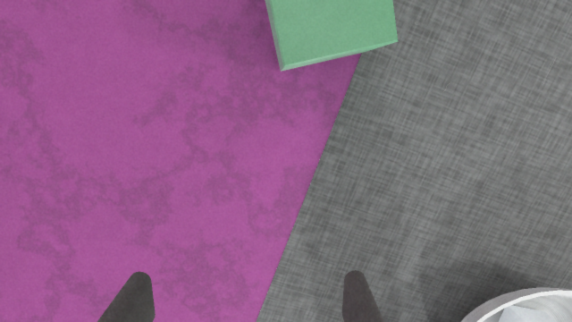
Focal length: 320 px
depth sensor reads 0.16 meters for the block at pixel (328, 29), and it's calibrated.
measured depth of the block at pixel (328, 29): 0.16 meters
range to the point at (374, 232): 0.255 meters
